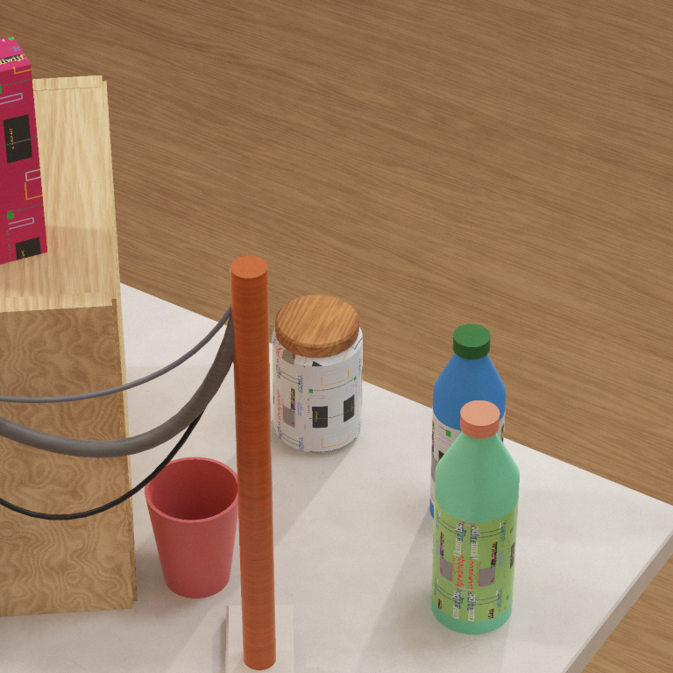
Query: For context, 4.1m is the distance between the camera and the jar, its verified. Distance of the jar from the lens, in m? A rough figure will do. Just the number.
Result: 4.1
